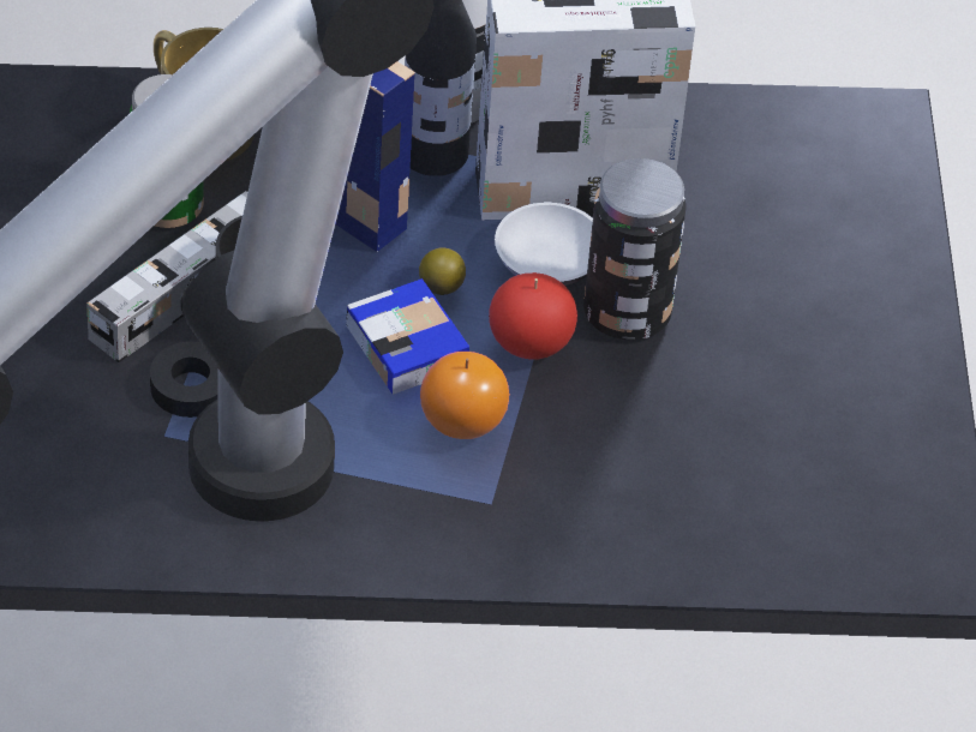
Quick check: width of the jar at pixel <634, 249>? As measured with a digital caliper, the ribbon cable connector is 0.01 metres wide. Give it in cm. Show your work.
Depth ≈ 281.7 cm
Edge pixels: (591, 244), (678, 253)
Size in the image = √((678 - 591)² + (253 - 244)²) = 87 px
Focal length ≈ 3450 px
Real size = depth × size in the image / focal length = 281.7 × 87 / 3450 = 7.1 cm
